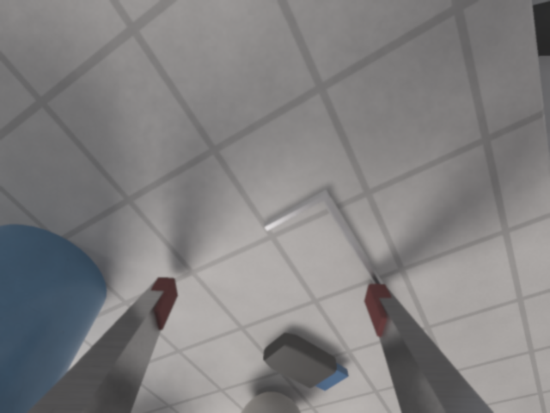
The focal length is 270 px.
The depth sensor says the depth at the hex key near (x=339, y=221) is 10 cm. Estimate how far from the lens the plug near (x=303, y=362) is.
13.1 cm.

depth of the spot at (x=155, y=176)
9.8 cm.

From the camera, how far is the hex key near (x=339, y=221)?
10 cm.

